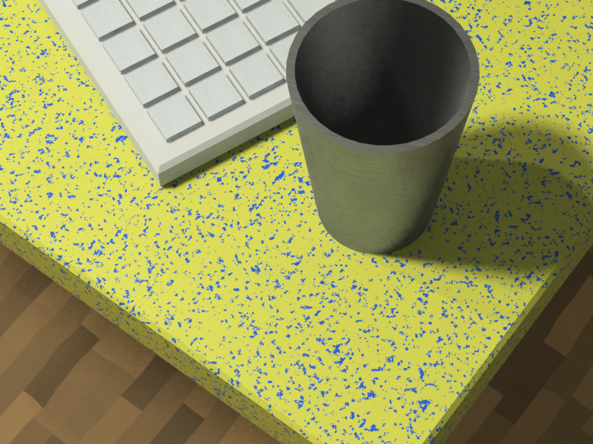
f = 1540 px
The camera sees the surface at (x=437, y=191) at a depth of 57.2 cm.
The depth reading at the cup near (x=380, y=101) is 59.2 cm.
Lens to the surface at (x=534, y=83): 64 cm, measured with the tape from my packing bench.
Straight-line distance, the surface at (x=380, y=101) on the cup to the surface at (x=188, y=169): 8.4 cm.
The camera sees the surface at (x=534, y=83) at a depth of 64 cm.
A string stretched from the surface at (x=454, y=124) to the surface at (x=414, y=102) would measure 6.8 cm.
